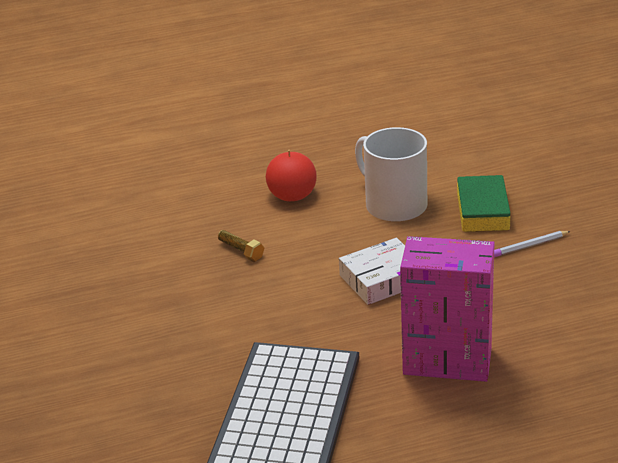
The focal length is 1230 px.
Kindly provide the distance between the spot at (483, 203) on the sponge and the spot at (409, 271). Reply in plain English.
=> About 36 cm apart.
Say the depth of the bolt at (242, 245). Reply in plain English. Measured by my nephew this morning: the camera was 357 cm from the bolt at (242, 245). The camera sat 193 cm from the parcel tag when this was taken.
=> 357 cm from the camera.
